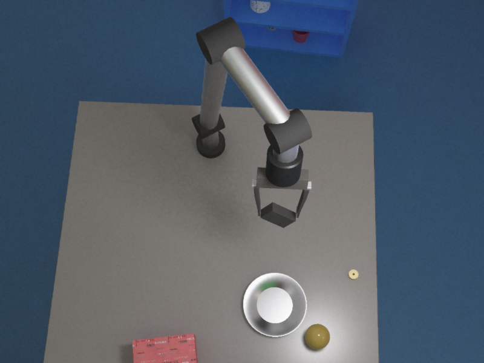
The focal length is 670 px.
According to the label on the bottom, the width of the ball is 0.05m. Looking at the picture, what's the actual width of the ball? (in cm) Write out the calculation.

Actual span = 5.0 cm (your figure)
Answer: 5.0 cm
